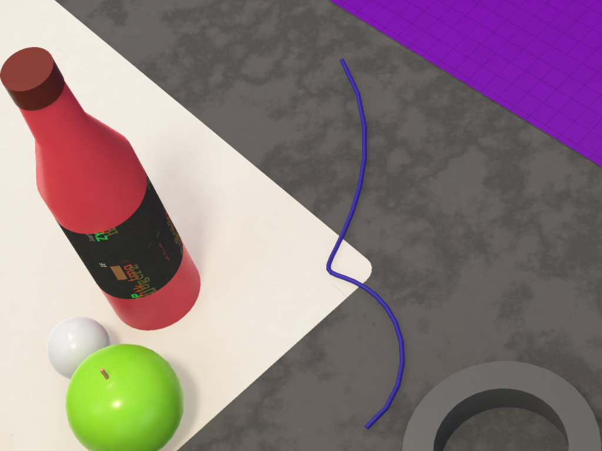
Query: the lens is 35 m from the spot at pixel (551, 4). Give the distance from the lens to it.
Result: I think there's been a mix-up: it looks like 2.214 m, not 35 m.
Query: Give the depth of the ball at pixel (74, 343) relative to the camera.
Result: Approximately 0.963 m.
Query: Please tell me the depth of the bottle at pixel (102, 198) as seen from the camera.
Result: Approximately 0.888 m.
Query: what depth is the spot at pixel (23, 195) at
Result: Approximately 1.088 m.
